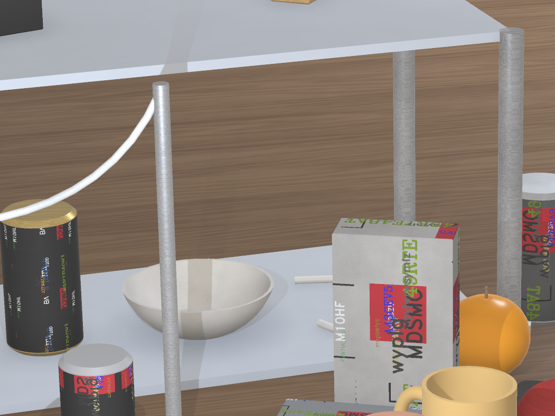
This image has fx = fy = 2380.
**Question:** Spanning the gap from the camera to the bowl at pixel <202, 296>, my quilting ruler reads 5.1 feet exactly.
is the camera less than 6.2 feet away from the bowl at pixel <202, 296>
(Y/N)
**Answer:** Y.

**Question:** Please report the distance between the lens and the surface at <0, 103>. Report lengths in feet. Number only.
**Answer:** 6.7

